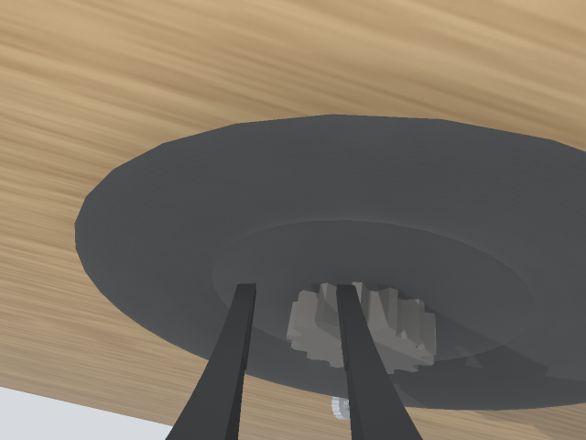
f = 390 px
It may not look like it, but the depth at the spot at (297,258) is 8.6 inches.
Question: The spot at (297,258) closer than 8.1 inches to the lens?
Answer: no

